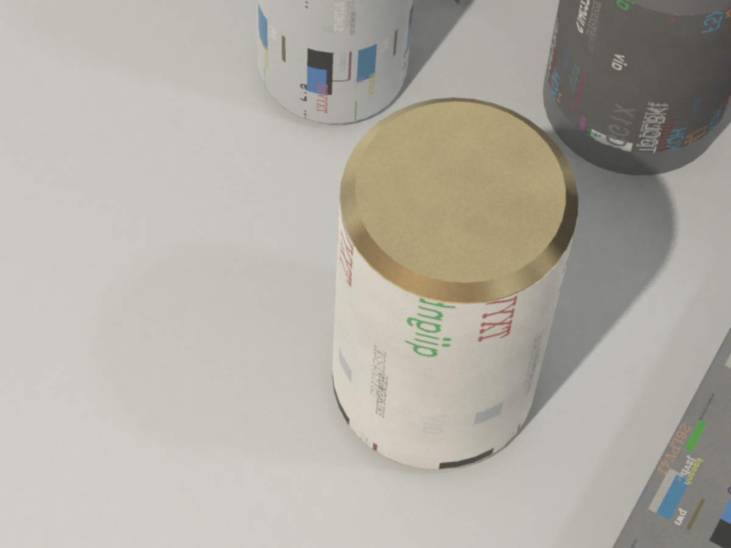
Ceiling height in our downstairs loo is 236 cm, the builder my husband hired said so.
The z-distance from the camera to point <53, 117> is 70 cm.
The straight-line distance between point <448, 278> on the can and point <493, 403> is 8 cm.
